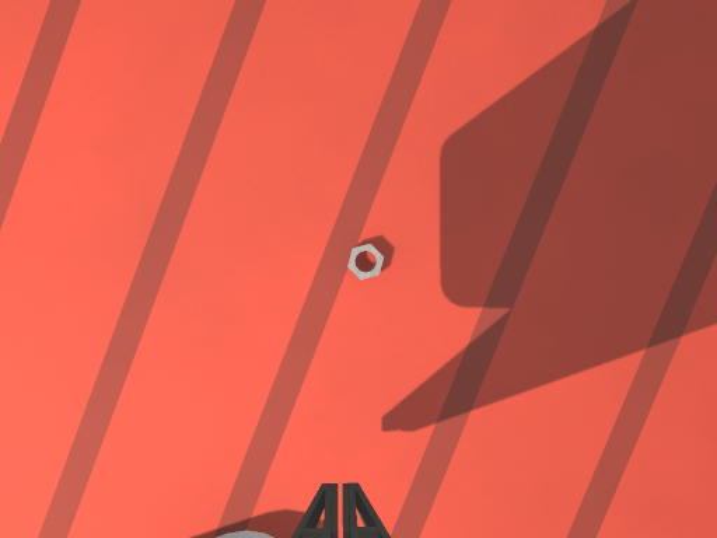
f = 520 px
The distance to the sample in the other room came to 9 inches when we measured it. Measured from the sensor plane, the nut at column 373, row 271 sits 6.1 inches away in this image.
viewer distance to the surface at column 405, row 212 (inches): 6.3
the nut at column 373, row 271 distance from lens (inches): 6.1
